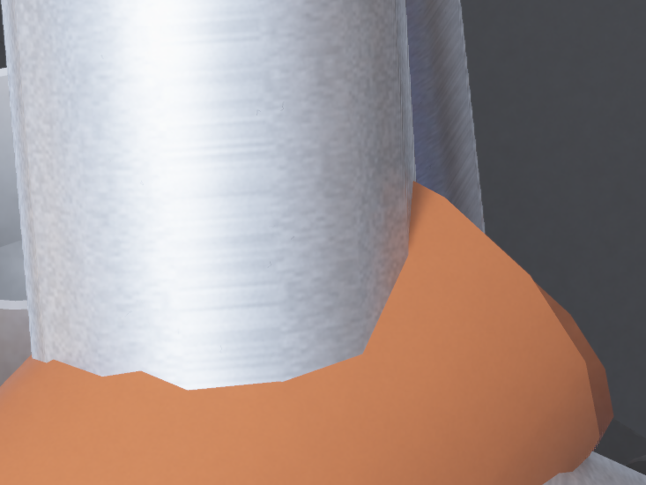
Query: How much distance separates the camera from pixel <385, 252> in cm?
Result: 38.9
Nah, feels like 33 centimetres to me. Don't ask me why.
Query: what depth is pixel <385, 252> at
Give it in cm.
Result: 38.9
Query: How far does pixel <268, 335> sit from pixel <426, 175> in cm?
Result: 17.2
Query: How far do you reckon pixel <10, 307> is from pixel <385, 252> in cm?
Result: 32.7
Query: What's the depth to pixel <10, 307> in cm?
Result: 70.2
